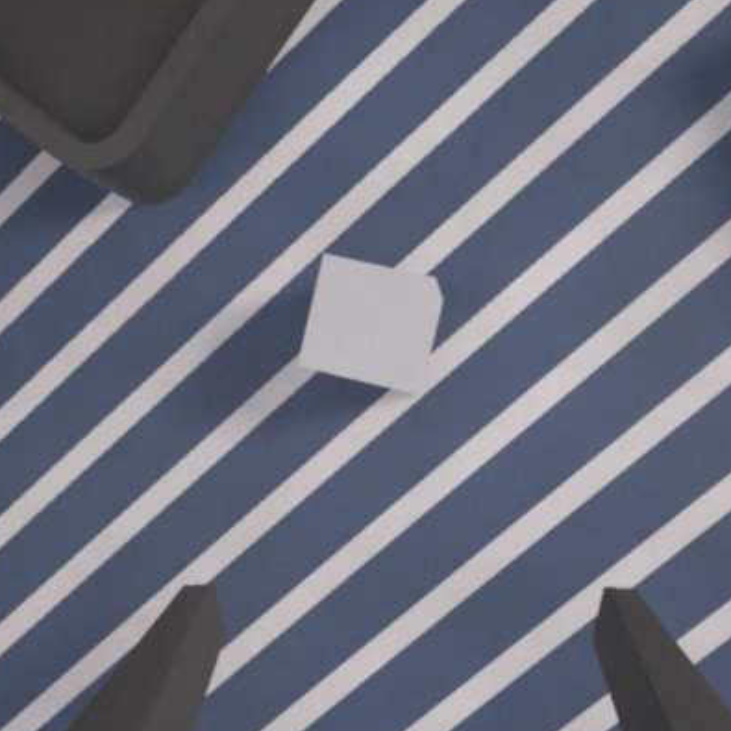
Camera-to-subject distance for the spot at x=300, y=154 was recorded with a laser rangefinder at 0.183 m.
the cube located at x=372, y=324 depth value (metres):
0.143
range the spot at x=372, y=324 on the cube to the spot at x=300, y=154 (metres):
0.072
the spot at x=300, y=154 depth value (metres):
0.183
